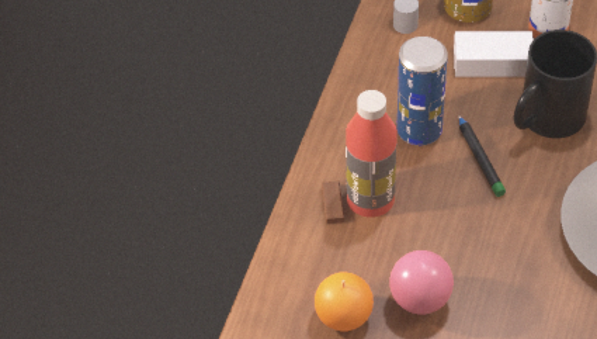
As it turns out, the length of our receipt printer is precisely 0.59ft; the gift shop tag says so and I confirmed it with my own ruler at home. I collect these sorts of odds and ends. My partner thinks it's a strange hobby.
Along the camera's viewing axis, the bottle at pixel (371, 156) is 5ft out.
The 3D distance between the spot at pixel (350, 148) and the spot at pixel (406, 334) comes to 0.7ft.
